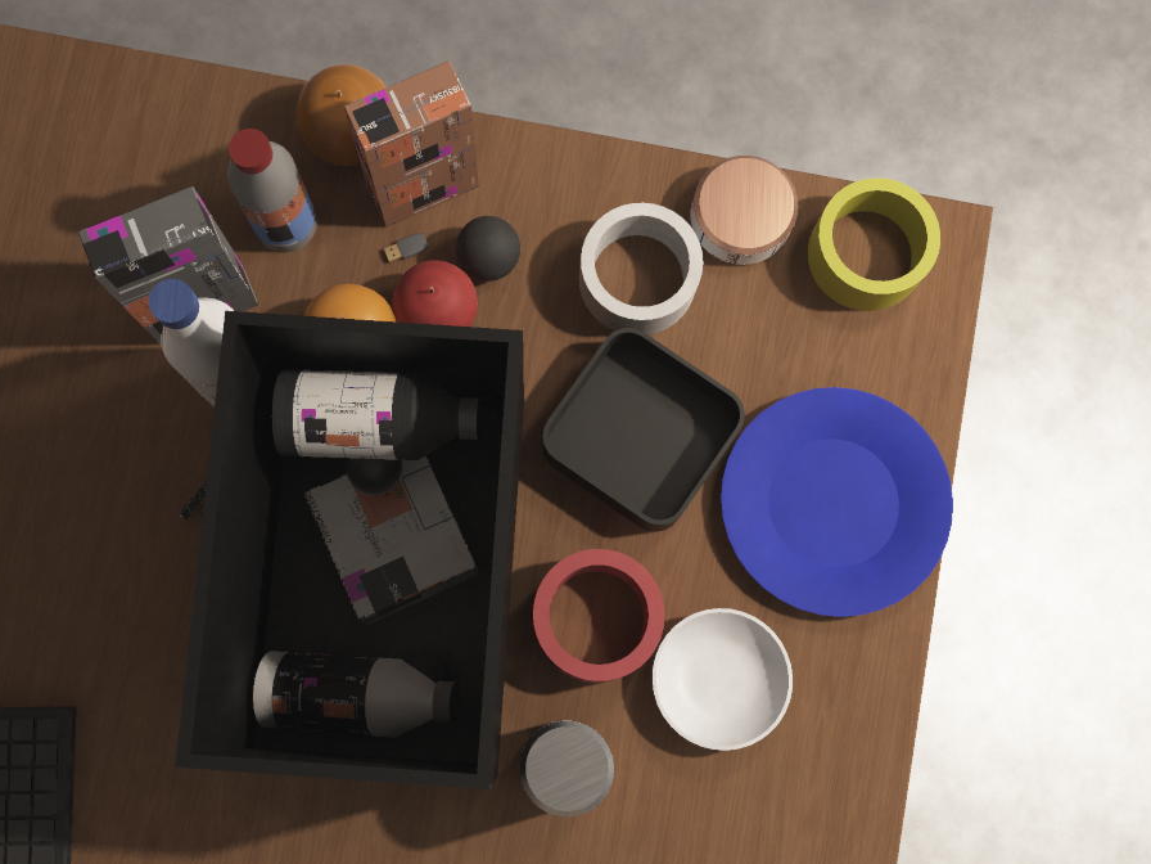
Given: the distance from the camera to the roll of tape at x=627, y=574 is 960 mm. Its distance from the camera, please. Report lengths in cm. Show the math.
Depth ≈ 96.0 cm (your figure)
So the depth is 96.0 cm.
